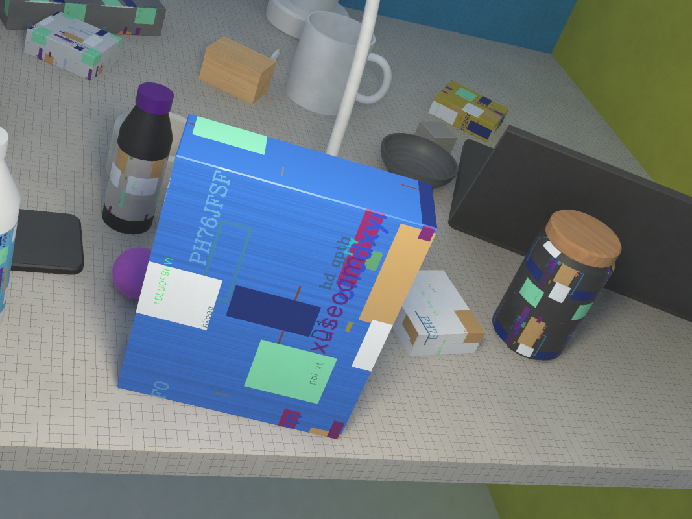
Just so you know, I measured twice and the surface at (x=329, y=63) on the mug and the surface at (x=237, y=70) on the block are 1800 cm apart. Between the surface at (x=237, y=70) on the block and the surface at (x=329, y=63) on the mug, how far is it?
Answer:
Roughly 11 cm. The 1800 cm figure must have the wrong number or unit.
